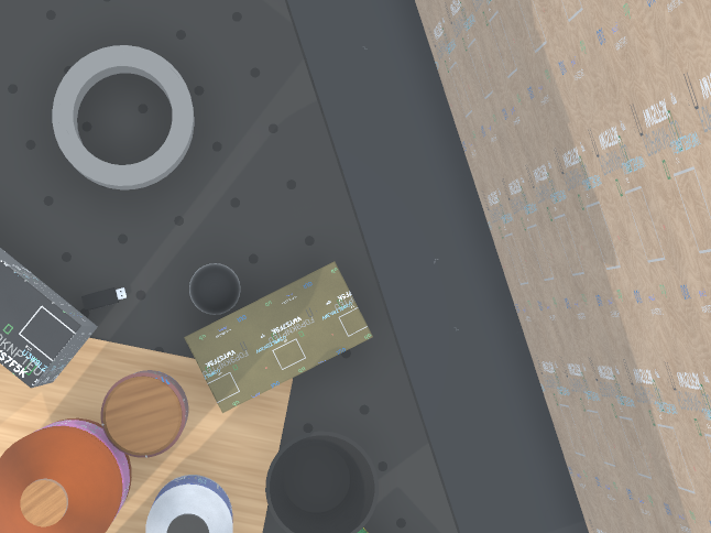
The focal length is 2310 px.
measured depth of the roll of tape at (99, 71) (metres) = 1.8
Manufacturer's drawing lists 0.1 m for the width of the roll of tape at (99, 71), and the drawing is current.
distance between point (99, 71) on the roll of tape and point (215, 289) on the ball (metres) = 0.2
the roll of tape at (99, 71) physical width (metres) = 0.1
